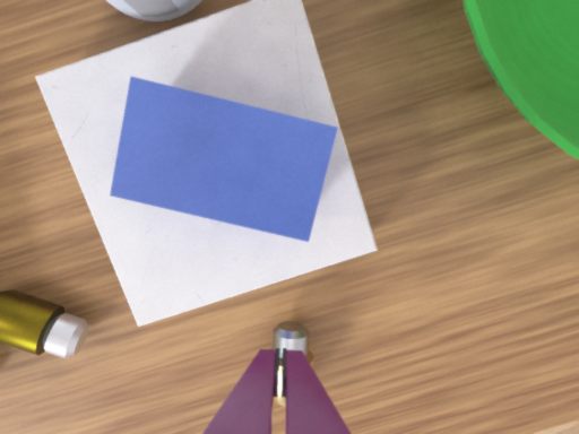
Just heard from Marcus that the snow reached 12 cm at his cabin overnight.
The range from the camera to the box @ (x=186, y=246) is 17.9 cm.
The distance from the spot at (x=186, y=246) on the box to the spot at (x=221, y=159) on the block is 5.8 cm.
